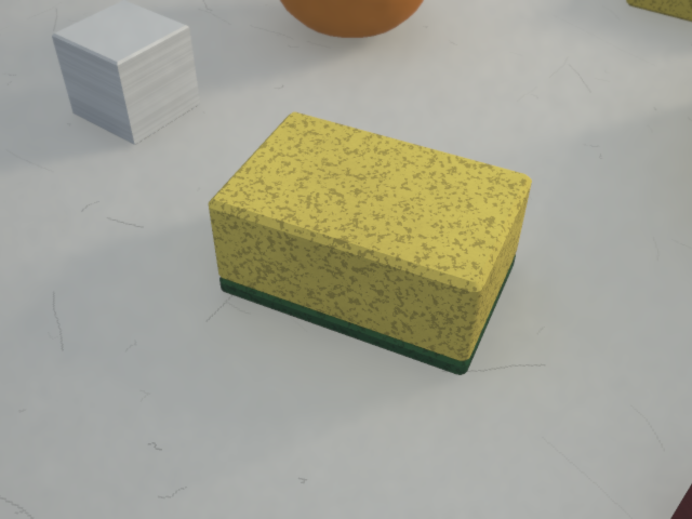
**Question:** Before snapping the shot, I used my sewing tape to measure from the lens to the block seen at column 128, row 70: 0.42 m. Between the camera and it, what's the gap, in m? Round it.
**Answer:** 0.42 m.

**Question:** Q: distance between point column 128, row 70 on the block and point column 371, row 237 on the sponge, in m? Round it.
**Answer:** 0.19 m.

